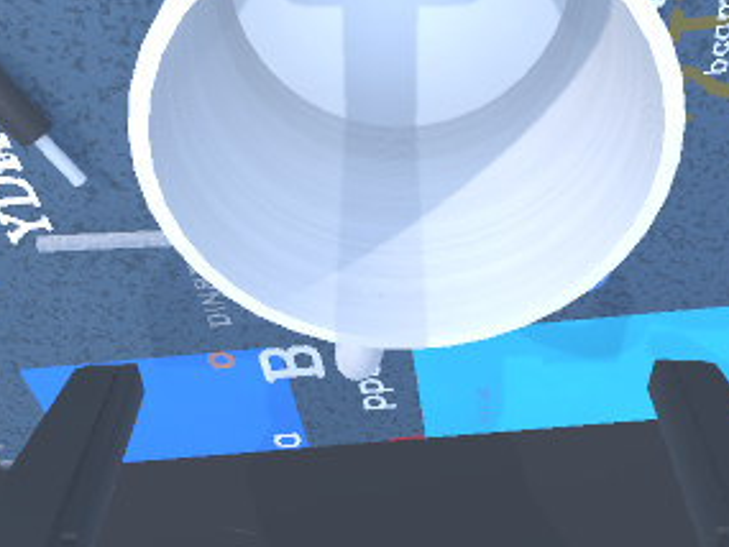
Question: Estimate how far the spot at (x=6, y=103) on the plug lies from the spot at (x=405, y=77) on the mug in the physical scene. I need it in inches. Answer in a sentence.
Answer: Going straight from the spot at (x=405, y=77) on the mug to the spot at (x=6, y=103) on the plug covers 4 inches.

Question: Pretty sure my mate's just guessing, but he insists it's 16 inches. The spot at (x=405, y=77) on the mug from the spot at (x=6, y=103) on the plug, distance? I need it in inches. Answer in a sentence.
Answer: The distance from the spot at (x=405, y=77) on the mug to the spot at (x=6, y=103) on the plug is 4 inches.

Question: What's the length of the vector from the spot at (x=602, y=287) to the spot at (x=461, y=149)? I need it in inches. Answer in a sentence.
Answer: The spot at (x=602, y=287) and the spot at (x=461, y=149) are 3.4 inches apart.

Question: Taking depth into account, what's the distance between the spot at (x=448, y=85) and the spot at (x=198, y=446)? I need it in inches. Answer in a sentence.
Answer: The vector from the spot at (x=448, y=85) to the spot at (x=198, y=446) has a length of 7.2 inches.

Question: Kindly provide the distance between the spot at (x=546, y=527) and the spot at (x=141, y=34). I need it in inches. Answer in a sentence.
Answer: The segment joining the spot at (x=546, y=527) and the spot at (x=141, y=34) has a length of 10.5 inches.

